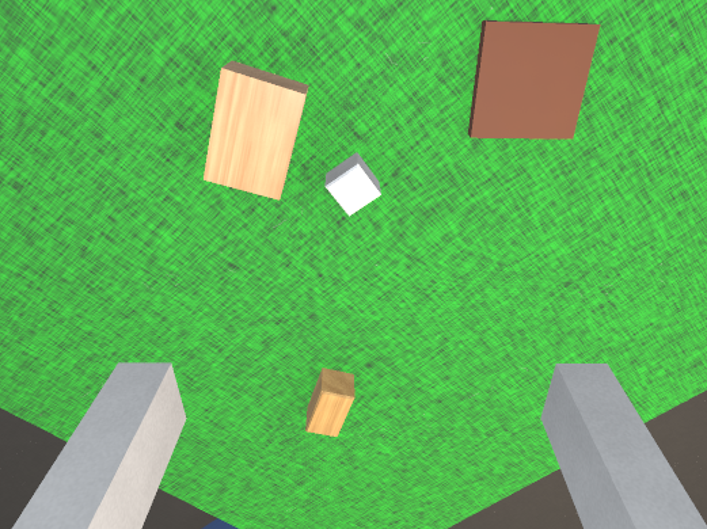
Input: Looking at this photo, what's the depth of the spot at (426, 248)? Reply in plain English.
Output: That's 35.5 cm.
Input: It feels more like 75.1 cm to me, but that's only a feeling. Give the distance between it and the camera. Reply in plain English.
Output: That's 35.5 cm.
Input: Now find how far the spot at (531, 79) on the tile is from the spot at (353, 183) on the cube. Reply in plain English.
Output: Just about 12.8 cm.
